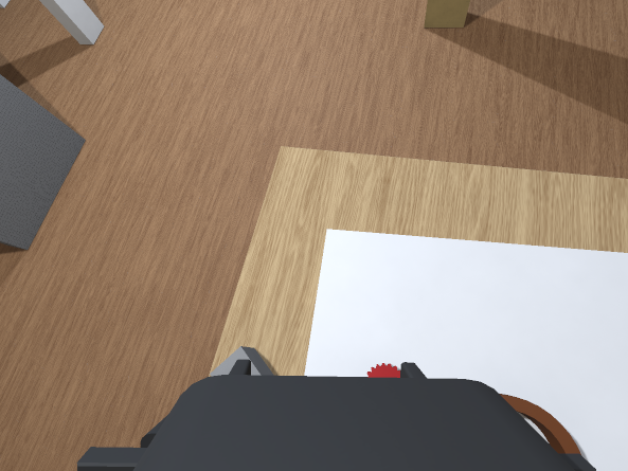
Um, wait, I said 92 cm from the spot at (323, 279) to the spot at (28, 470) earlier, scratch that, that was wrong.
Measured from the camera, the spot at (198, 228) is 116 cm away.
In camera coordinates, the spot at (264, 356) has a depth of 33 cm.
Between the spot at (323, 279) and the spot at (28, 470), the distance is 124 cm.
